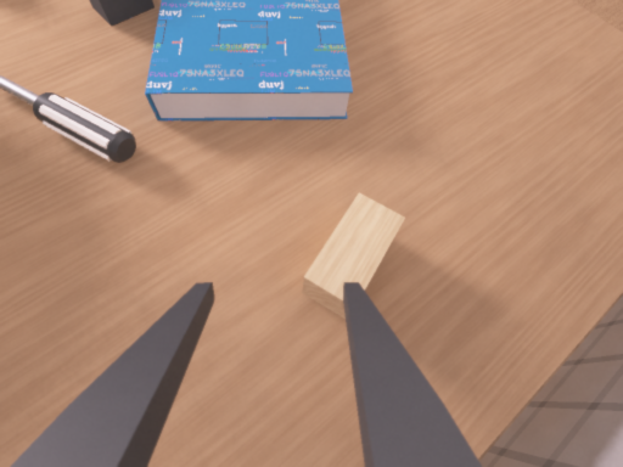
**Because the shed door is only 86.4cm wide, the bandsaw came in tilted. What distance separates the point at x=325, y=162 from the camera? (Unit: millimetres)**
That's 243 mm.

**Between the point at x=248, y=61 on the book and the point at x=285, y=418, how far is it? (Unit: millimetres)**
Approximately 225 mm.

